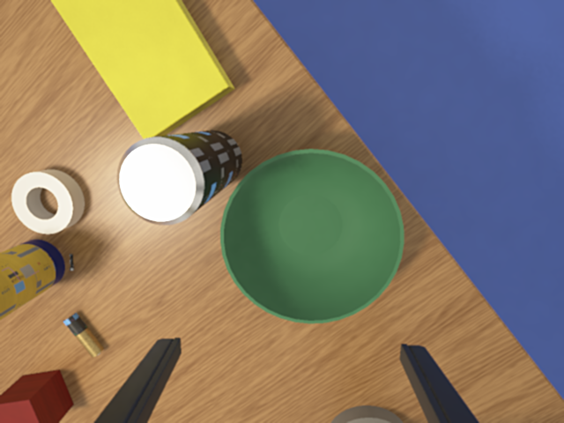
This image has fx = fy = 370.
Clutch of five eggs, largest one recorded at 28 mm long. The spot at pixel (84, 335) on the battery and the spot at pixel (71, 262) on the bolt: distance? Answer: Roughly 79 mm in a straight line.
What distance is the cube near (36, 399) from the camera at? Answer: Depth: 380 mm.
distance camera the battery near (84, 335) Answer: Looks like 389 mm.
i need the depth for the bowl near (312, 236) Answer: The camera is 352 mm from the bowl near (312, 236).
